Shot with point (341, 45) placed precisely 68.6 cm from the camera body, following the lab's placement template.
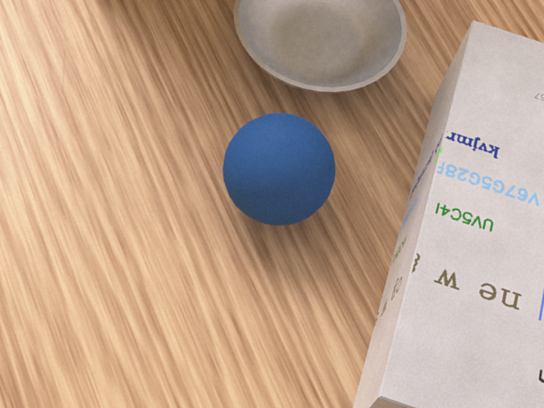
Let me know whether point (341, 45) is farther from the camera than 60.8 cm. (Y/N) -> Y
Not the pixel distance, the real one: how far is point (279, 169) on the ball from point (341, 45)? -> Approximately 17.3 cm
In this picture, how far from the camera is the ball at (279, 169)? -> Approximately 55.4 cm
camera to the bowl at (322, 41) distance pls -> Approximately 68.5 cm
